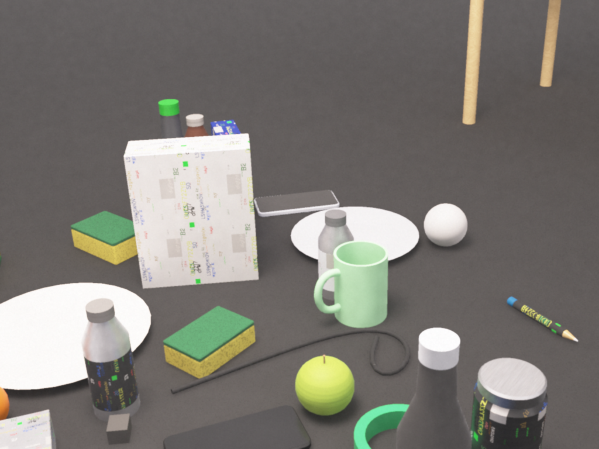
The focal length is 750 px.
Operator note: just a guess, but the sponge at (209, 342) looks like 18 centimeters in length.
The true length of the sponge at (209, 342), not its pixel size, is 10.8 centimeters.
